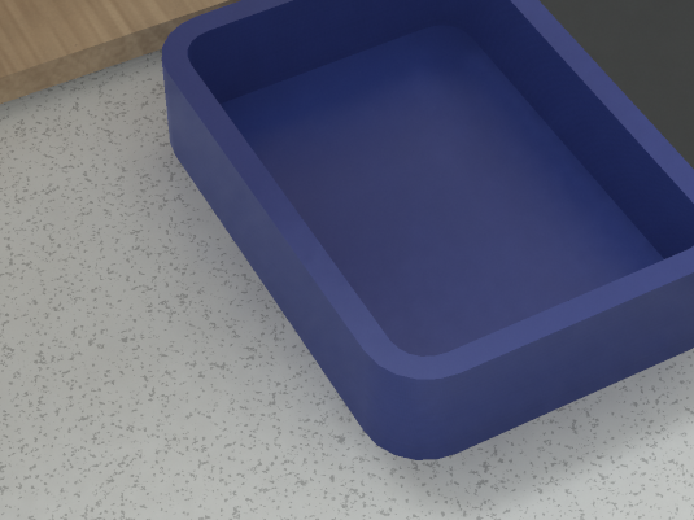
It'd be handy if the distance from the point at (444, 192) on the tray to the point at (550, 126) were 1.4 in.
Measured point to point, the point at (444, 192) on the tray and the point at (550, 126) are 1.5 in apart.
